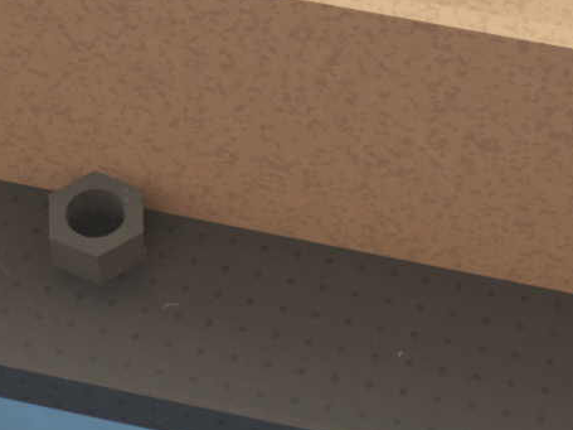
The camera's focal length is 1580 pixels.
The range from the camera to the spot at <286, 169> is 20.8 inches.
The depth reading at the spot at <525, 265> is 21.3 inches.
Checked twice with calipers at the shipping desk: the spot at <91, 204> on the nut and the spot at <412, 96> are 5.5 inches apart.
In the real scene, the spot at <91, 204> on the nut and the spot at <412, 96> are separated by 5.5 inches, point to point.
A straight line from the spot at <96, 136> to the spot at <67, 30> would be 2.1 inches long.
